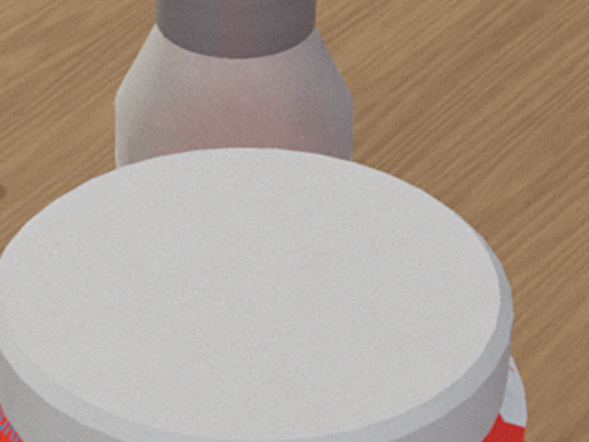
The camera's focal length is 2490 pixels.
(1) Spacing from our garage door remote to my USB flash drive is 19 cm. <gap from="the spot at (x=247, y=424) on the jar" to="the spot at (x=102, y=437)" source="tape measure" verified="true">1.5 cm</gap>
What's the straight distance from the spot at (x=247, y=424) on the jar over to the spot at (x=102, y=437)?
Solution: 1.5 cm
